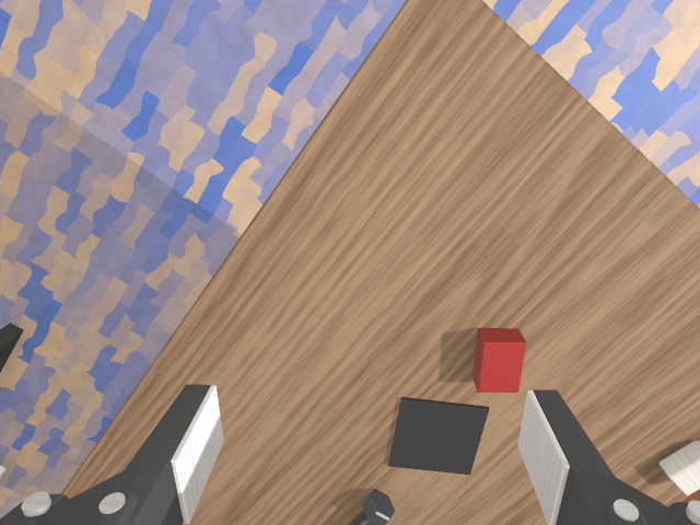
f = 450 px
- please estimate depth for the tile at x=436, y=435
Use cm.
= 46.1
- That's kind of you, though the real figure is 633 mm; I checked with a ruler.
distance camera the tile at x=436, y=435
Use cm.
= 63.3
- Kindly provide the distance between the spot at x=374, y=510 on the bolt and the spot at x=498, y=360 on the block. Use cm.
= 29.6
